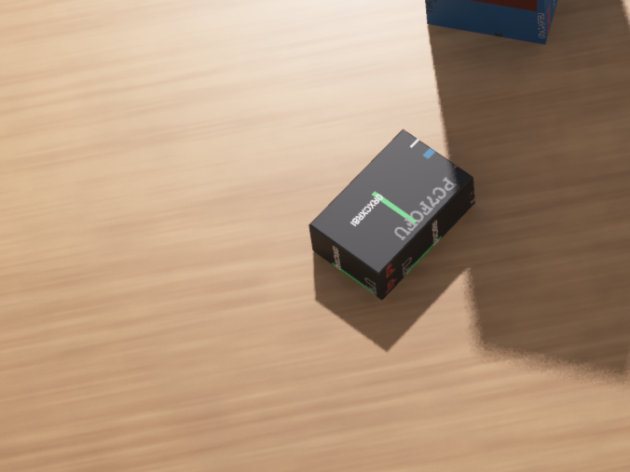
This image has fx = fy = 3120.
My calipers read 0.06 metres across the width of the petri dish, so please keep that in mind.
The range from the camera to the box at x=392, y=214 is 1.54 metres.
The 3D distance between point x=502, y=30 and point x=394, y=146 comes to 0.1 metres.
